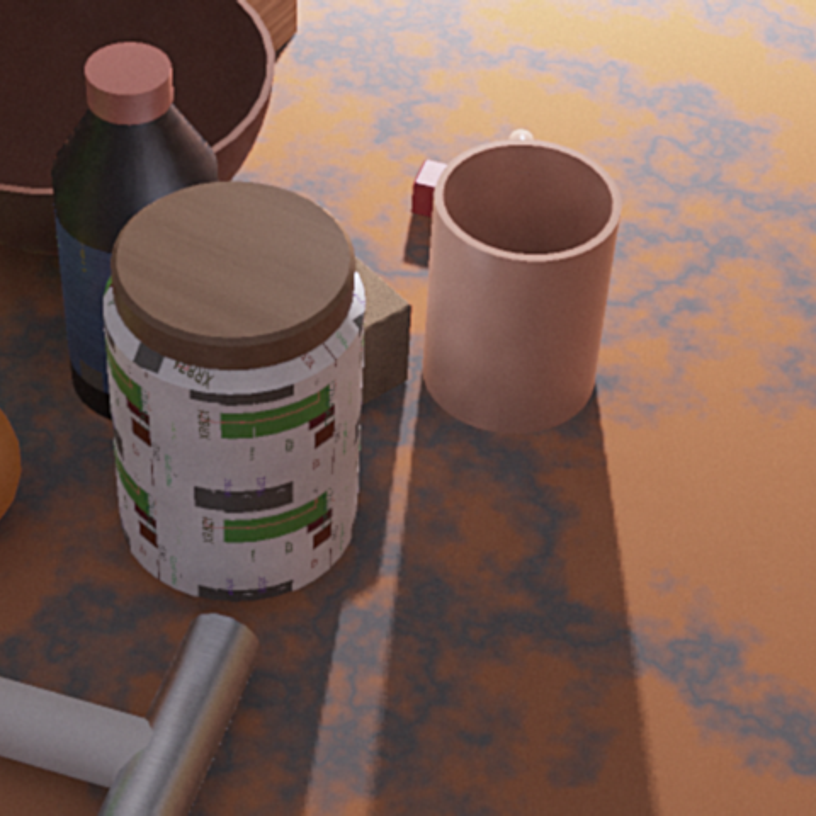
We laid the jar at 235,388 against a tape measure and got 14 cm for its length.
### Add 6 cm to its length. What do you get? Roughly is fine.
It works out to 20 cm.

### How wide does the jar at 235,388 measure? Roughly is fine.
8 cm wide.

